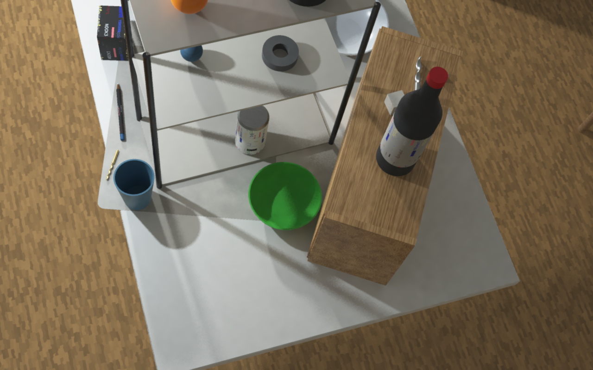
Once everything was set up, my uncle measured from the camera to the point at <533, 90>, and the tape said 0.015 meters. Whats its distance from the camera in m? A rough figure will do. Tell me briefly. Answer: About 2.9 meters, going by the photo. Is 0.015 meters a typo?
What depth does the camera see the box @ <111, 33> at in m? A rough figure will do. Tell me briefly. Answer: I'd say 1.8 meters.
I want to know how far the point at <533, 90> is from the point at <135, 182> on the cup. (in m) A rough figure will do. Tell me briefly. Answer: About 1.6 meters.
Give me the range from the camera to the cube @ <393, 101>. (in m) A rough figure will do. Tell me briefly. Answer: 1.6 meters, roughly.
